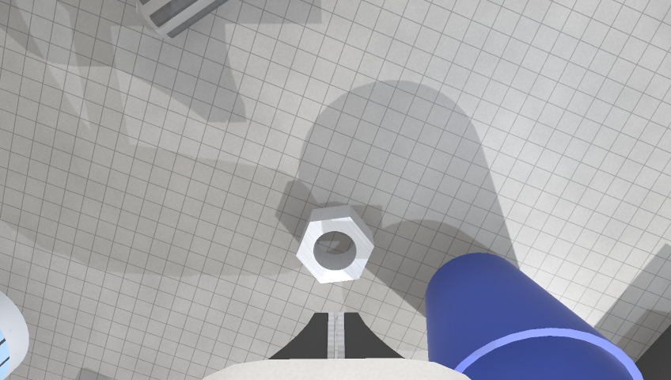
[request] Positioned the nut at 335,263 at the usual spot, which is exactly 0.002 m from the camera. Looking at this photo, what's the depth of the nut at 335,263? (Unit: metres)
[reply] About 0.213 m, going by the photo. Is 0.002 m a typo?
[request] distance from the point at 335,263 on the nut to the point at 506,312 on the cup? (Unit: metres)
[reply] approximately 0.084 m
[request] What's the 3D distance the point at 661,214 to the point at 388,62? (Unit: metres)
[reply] approximately 0.152 m
